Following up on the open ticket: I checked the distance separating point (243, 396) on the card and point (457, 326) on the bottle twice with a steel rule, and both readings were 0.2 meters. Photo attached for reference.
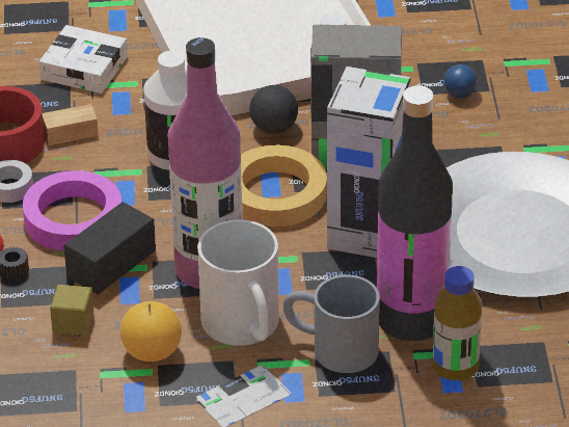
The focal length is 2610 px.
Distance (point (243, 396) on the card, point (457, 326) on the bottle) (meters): 0.2
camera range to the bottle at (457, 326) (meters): 2.3
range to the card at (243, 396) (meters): 2.3
